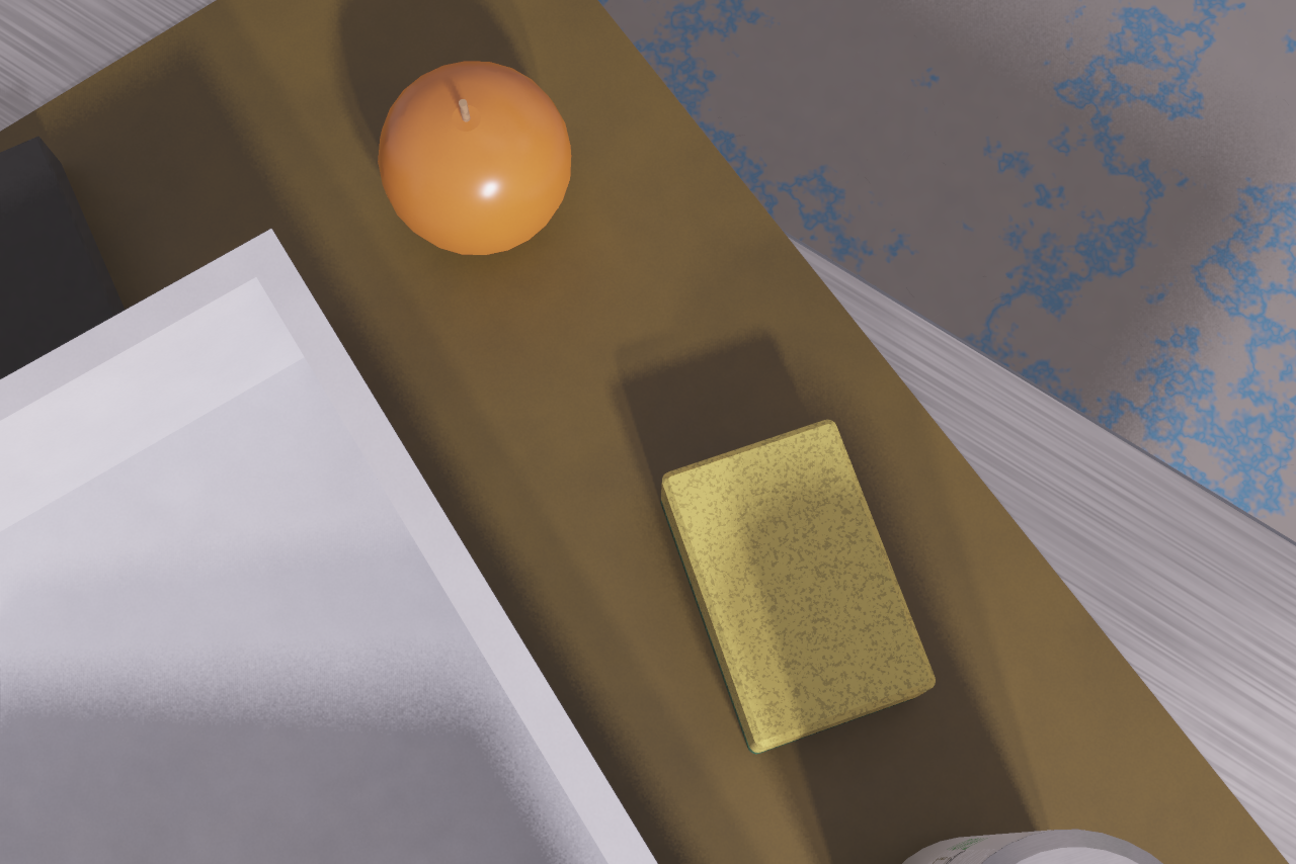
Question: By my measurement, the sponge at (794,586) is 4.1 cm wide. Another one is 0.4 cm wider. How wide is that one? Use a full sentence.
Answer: That comes to 4.5 cm.

